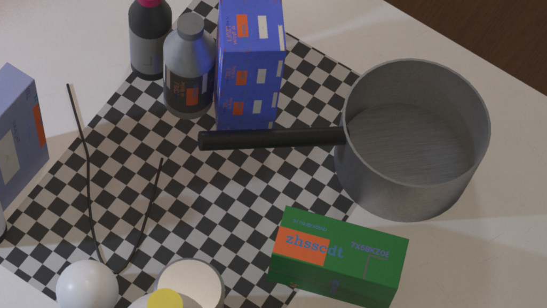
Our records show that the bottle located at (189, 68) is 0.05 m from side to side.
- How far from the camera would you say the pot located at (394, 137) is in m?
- 1.19 m
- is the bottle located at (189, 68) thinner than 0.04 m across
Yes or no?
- no
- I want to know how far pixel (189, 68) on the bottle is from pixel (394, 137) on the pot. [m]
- 0.23 m
